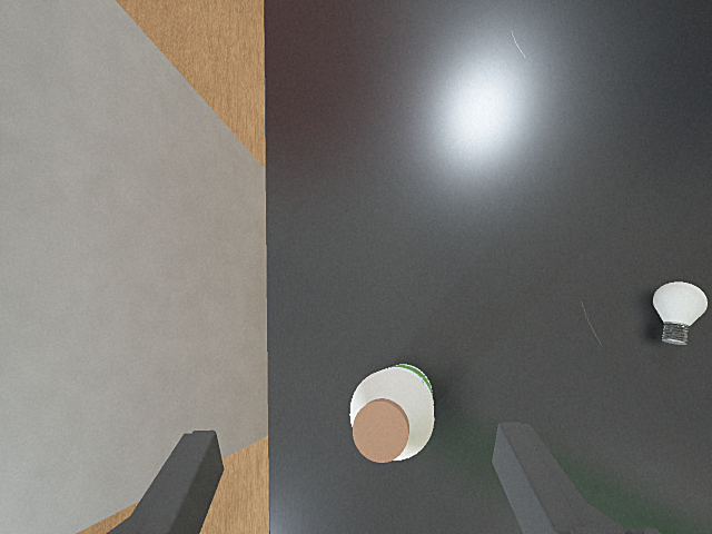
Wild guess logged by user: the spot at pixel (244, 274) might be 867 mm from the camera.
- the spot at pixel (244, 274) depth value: 1076 mm
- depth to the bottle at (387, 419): 181 mm
